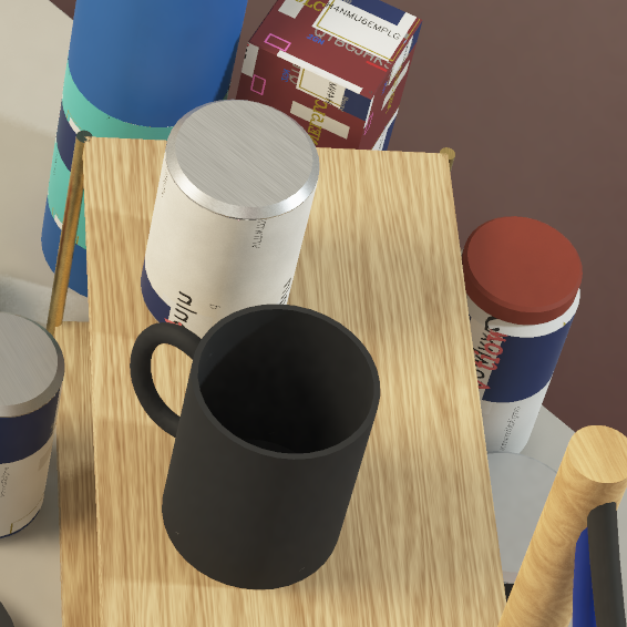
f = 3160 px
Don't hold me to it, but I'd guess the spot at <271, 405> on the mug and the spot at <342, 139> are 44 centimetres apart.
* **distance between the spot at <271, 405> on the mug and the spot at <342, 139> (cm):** 21
